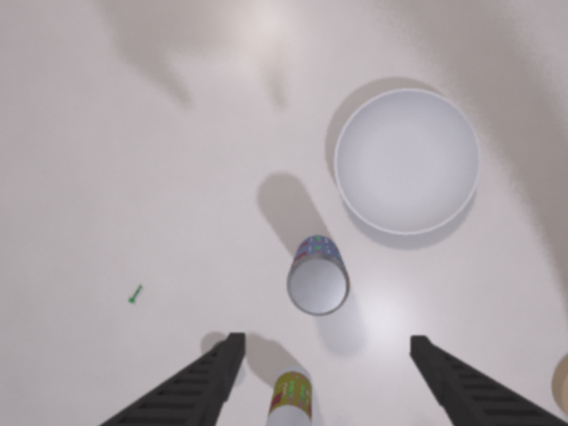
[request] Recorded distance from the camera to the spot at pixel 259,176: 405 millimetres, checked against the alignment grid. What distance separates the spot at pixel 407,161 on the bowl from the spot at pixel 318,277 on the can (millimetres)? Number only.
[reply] 199
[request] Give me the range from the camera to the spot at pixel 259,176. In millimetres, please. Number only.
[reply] 405
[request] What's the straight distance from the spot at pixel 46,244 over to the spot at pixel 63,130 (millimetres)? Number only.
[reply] 145
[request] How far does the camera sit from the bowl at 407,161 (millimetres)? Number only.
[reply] 382
